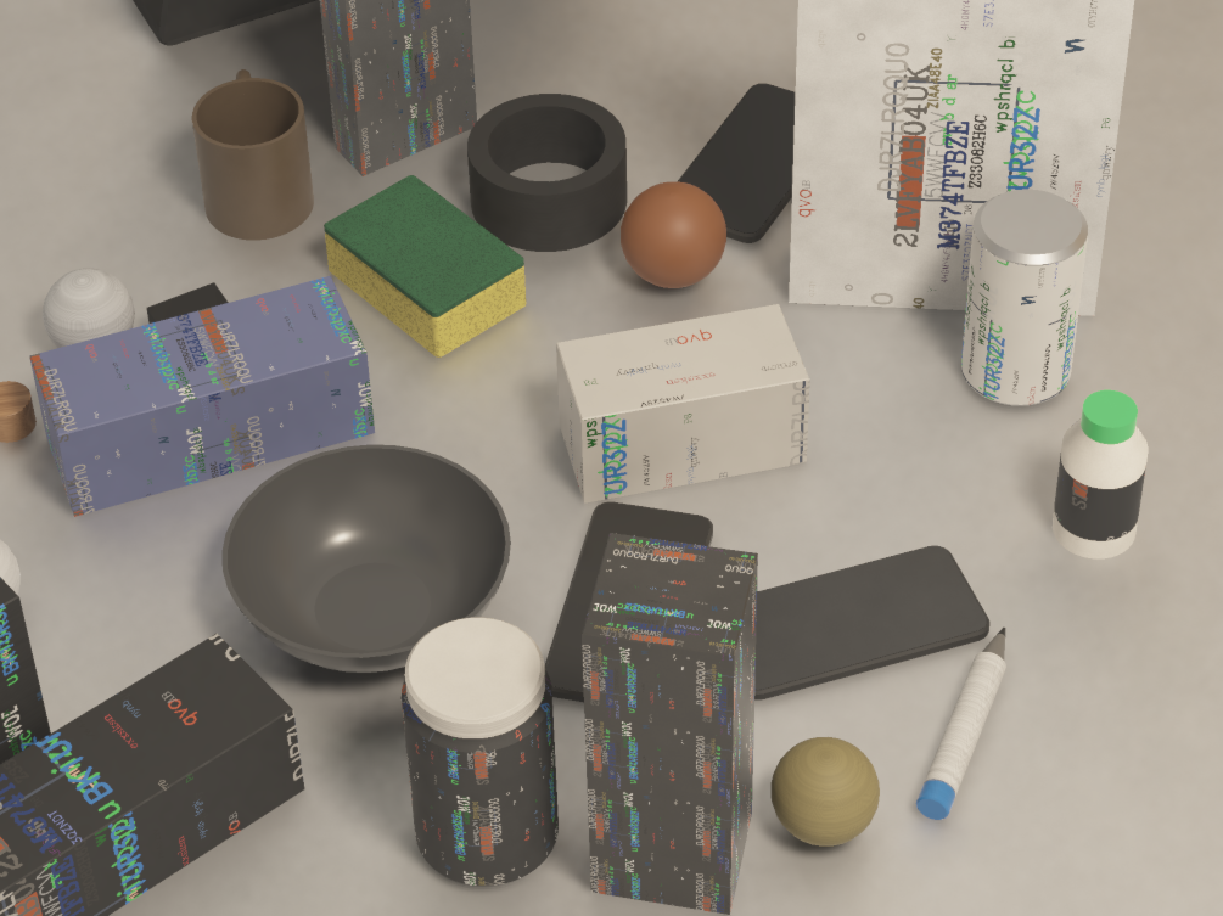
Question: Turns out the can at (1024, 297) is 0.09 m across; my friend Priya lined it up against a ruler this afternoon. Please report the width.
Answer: 0.09 m

